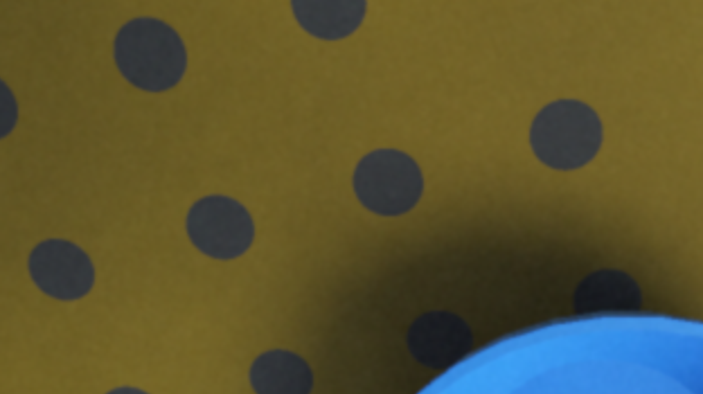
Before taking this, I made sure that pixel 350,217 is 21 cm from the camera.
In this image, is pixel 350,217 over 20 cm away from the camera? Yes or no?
yes
